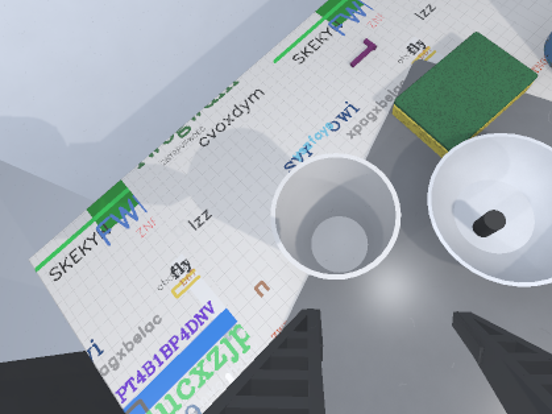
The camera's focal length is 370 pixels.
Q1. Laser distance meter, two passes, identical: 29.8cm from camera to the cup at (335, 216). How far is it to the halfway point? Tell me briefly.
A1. It works out to 14.9cm.

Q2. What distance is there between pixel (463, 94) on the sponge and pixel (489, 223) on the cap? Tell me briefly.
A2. Straight line: 11cm.

